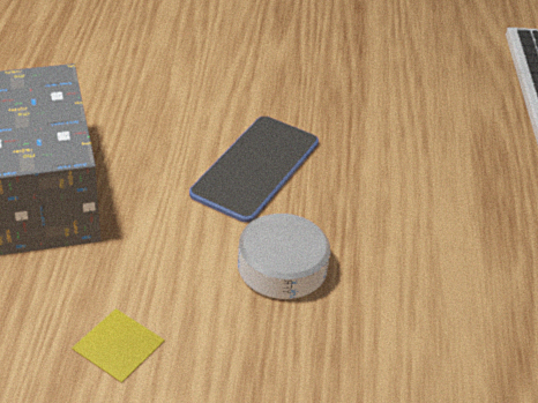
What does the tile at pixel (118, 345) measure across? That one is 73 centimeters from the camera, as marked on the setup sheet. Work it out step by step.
Depth = 73.0 cm (your figure)
Opposite edges: (97, 366), (139, 323)
Apparent size = √((139 − 97)² + (366 − 323)²) = 60 px
Focal length ≈ 930 px
Physical size = depth × apparent size ÷ focal length = 73.0 × 60 ÷ 930 = 4.7 cm
